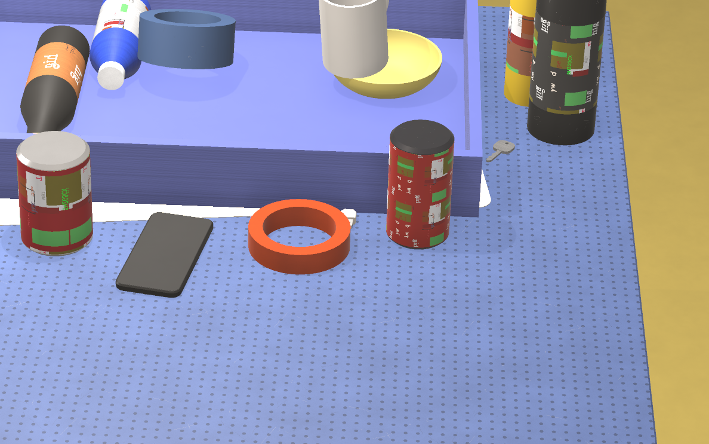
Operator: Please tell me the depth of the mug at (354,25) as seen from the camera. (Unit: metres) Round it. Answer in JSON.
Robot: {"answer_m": 2.7}
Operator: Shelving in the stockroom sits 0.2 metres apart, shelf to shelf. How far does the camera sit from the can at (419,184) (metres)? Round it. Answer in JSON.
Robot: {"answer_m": 2.5}
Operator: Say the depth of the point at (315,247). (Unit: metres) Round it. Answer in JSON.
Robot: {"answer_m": 2.5}
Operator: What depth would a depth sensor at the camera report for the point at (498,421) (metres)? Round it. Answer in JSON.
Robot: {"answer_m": 2.3}
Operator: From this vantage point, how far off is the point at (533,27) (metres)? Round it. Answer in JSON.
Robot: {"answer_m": 2.7}
